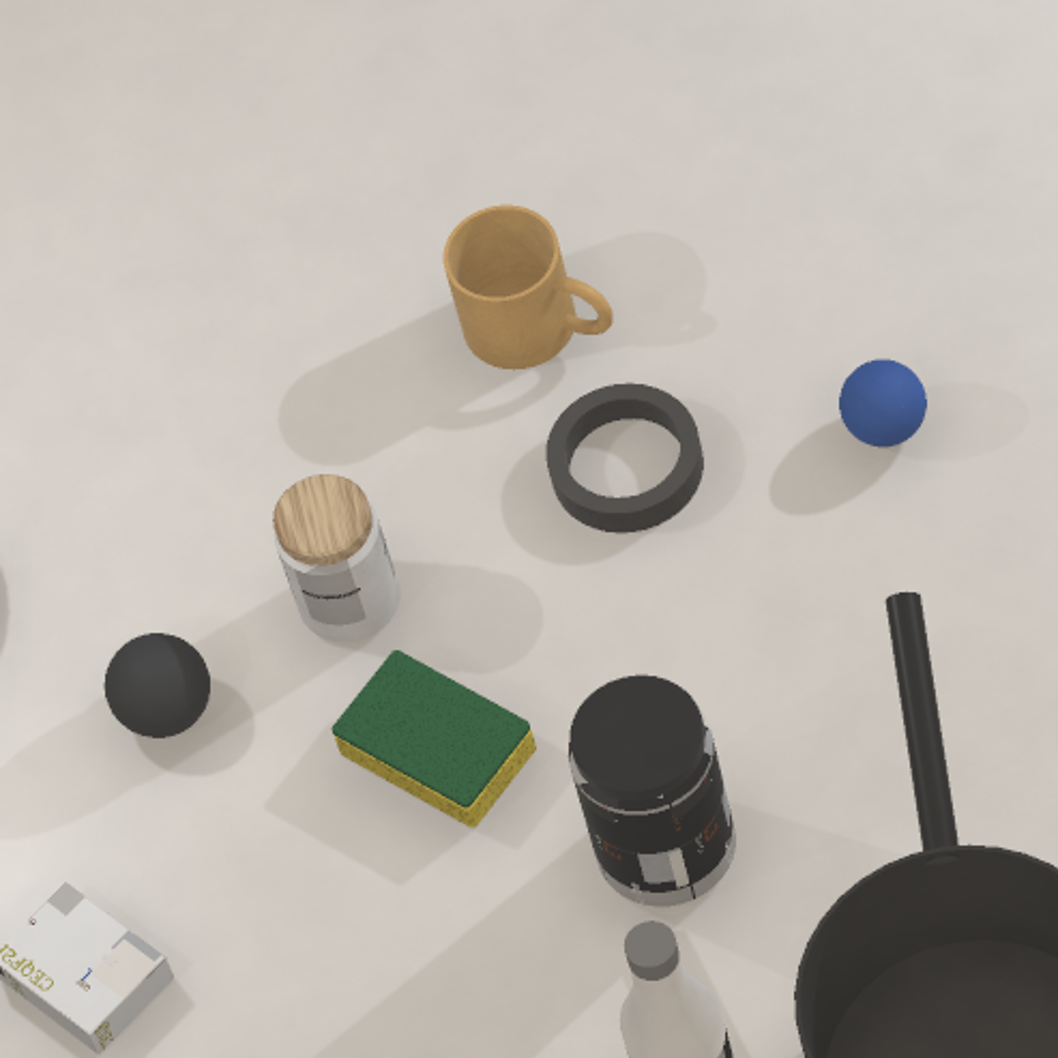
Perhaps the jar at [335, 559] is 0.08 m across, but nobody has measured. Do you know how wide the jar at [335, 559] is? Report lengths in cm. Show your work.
Depth ~ 354.0 cm
Endpoints: (285, 574), (385, 541)
Span in pixels = sqrt((385 - 285)**2 + (574 - 541)**2) = 105 px
Focal length ~ 5620 px
Real span = depth * span in pixels / focal length = 354.0 * 105 / 5620 = 6.6 cm
